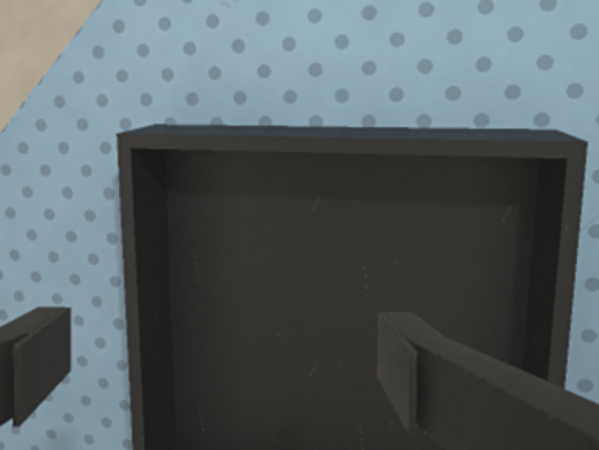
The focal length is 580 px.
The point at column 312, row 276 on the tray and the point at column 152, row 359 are 96 millimeters apart.
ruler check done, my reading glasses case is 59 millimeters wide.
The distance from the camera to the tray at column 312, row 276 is 314 millimeters.
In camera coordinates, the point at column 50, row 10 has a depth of 1067 millimeters.
